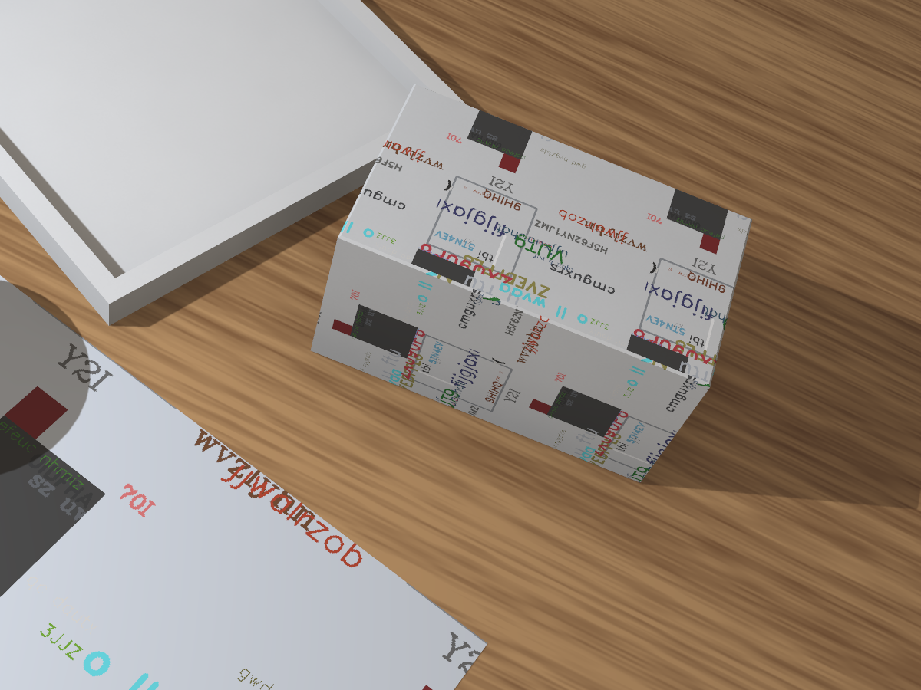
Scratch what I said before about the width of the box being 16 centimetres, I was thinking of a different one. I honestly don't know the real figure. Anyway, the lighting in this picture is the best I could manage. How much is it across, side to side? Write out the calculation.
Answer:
Depth ≈ 43.1 cm
Edges: (350, 212), (716, 359)
Size in pixels = √((716 - 350)² + (359 - 212)²) = 394 px
Focal length ≈ 1350 px
Physical size = depth · size in pixels / focal length = 43.1 · 394 / 1350 = 12.6 cm
